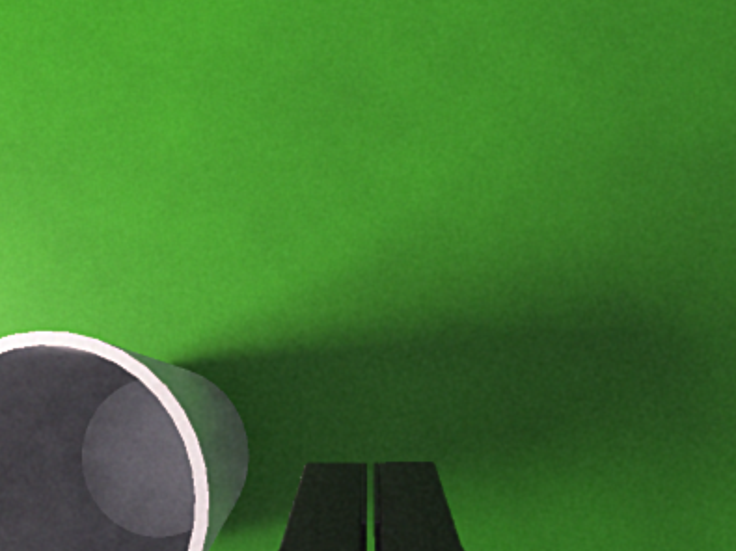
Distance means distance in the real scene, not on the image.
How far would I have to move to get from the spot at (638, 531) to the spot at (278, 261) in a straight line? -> Around 12.9 centimeters.
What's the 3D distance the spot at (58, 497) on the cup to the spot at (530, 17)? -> Around 19.4 centimeters.
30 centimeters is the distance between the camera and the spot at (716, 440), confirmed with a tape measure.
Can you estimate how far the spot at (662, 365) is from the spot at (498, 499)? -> I get 6.1 centimeters.
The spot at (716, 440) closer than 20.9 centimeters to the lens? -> no
